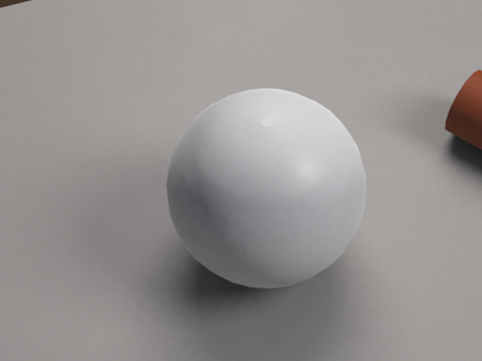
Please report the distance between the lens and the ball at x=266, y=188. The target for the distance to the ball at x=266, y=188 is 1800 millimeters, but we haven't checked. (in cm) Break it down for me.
Actual size ≈ 6.0 cm
Edges: (181, 135), (350, 240)
Size in pixels = √((350 − 181)² + (240 − 135)²) = 199 px
Focal length ≈ 980 px
Depth = focal length × actual size / size in pixels = 980 × 6.0 / 199 = 29.5 cm
